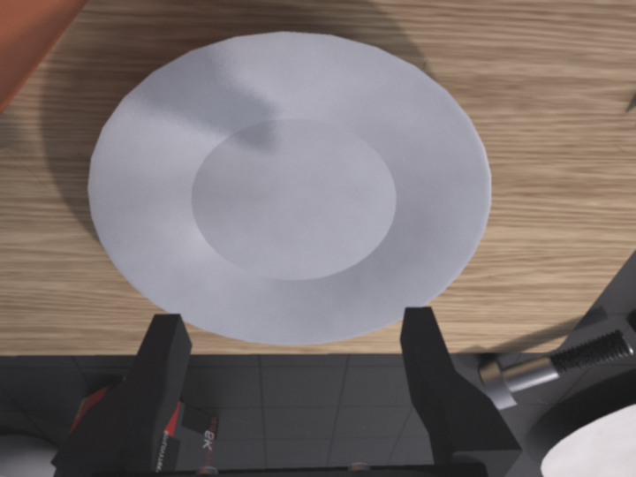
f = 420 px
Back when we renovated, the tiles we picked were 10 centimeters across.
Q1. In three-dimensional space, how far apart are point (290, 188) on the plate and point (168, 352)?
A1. 8.3 centimeters

